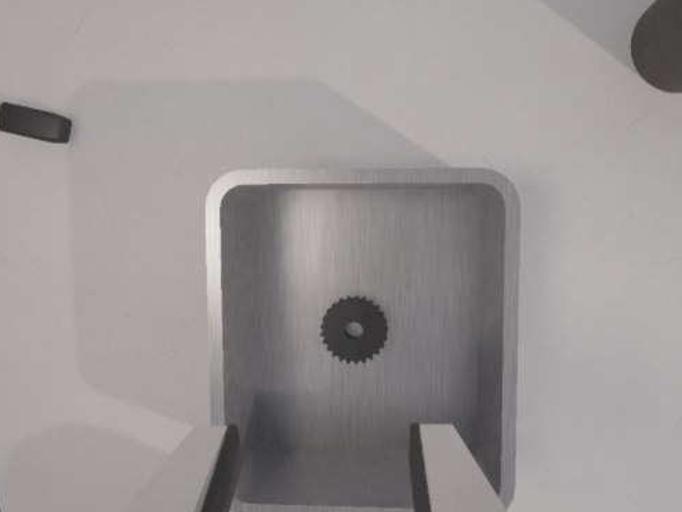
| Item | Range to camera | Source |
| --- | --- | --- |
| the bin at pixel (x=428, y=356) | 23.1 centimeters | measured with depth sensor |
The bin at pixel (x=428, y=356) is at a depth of 23.1 centimeters.
